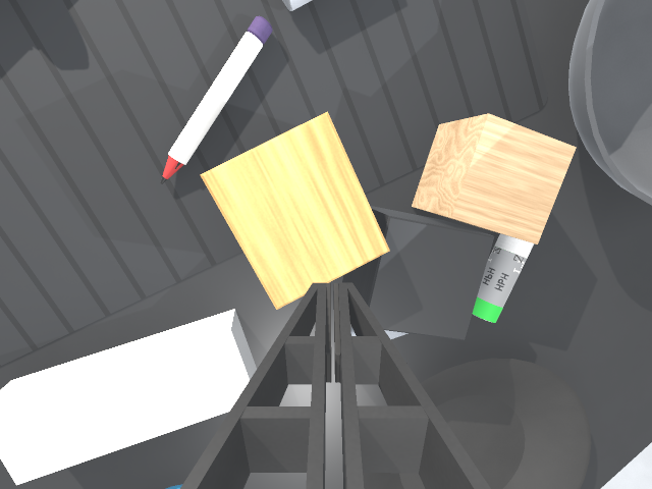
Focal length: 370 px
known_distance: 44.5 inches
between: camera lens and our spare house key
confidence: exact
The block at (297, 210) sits 5.2 inches from the camera.
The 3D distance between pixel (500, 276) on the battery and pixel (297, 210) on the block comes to 5.3 inches.
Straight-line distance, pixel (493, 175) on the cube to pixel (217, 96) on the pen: 5.1 inches.
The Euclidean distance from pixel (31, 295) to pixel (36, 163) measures 2.6 inches.
